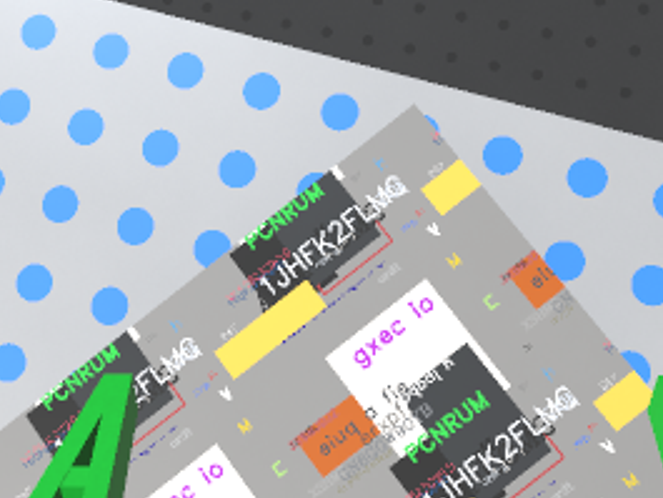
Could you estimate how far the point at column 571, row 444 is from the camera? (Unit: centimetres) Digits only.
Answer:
19.5
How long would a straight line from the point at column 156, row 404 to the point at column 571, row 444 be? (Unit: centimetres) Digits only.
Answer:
8.2
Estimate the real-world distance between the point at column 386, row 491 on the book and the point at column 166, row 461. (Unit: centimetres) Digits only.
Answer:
4.4
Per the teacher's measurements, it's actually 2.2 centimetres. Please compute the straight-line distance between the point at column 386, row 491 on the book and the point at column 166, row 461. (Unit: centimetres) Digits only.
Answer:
2.2
